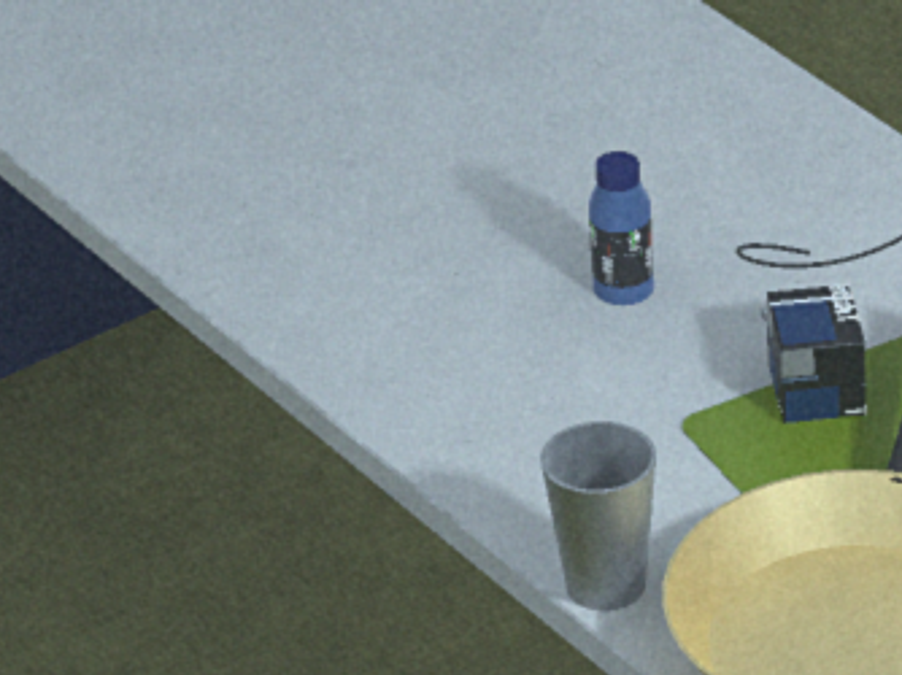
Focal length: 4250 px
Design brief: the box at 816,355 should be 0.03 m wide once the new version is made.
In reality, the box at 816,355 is 0.06 m wide.
